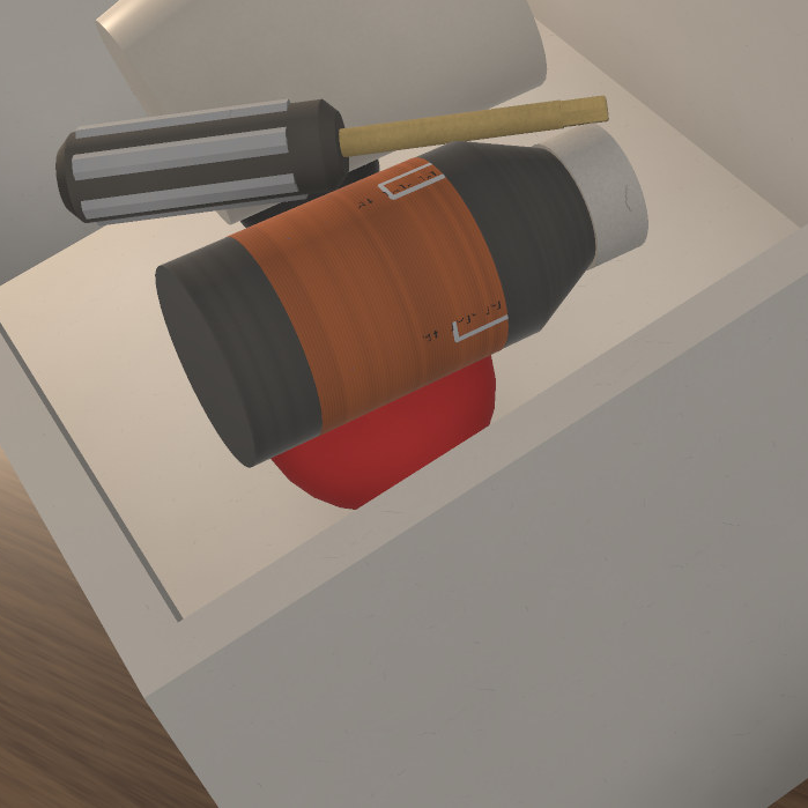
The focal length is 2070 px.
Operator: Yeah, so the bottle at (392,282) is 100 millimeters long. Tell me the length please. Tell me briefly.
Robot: The true length of the bottle at (392,282), not its pixel size, is 100 millimeters.
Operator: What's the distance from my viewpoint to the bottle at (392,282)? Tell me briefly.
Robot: Along the camera's viewing axis, the bottle at (392,282) is 401 millimeters out.
